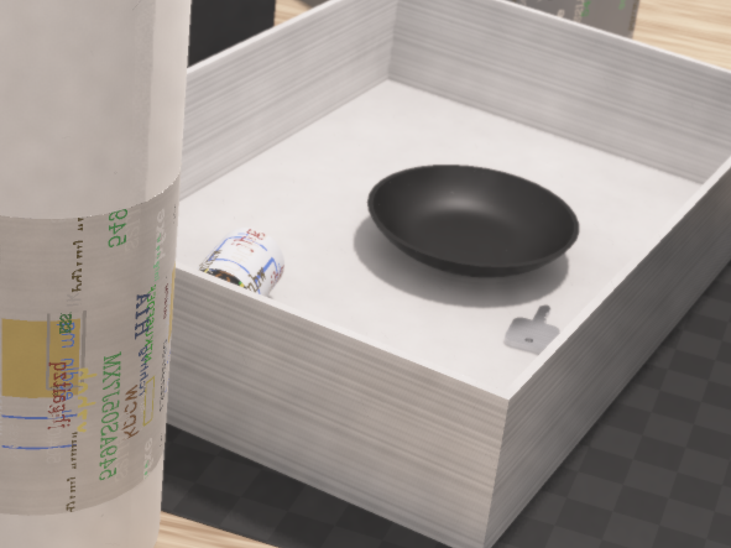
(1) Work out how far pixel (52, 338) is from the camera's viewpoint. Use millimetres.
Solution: 533 mm
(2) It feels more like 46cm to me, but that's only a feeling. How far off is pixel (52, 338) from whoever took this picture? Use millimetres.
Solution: 533 mm
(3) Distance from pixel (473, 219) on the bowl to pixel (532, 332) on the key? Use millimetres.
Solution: 110 mm
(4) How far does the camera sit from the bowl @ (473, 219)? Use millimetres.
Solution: 859 mm
